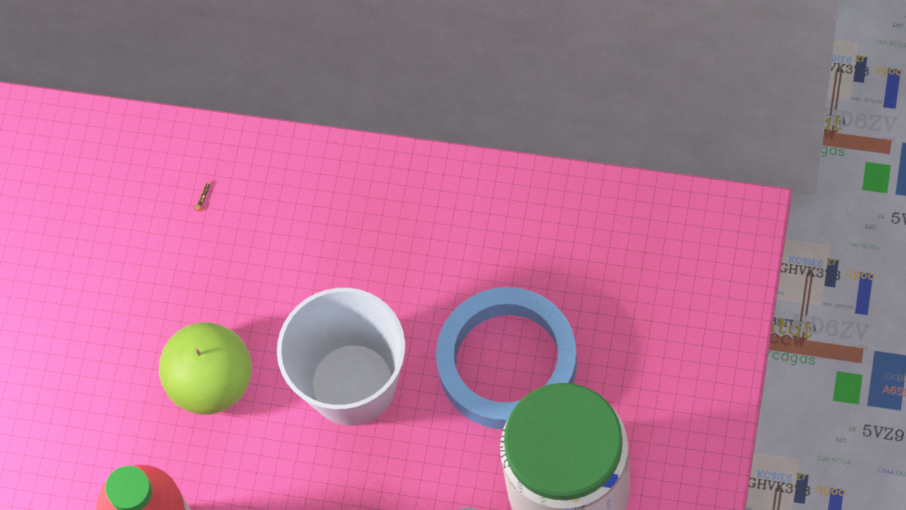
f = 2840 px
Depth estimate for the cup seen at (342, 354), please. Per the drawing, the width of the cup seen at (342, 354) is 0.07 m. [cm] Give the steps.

Physical size: about 7.0 cm, as given
Endpoints: (294, 310), (394, 392)
Size in pixels = sqrt((394 - 294)^2 + (392 - 310)^2) = 129 px
Distance = focal length * physical size / size in pixels = 2840 * 7.0 / 129 = 154.1 cm
